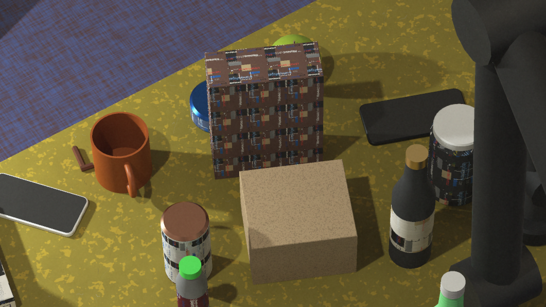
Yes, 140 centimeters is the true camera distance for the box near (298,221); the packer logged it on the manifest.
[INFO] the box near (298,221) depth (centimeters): 140
